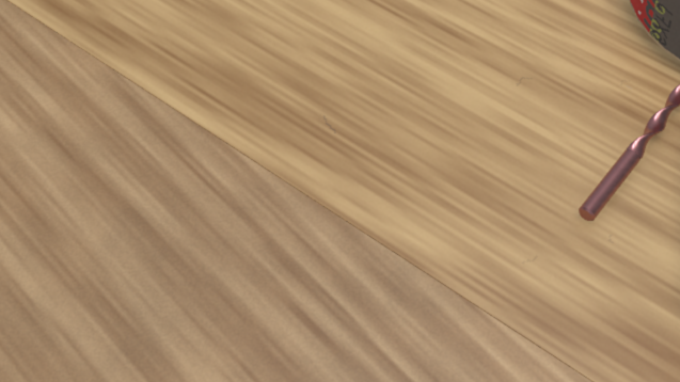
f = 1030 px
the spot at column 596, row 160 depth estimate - 27.9 centimeters
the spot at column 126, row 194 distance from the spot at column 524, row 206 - 10.7 centimeters
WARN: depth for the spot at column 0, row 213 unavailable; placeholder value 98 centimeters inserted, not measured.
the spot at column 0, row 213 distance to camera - 28.8 centimeters
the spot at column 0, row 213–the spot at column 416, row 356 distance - 12 centimeters
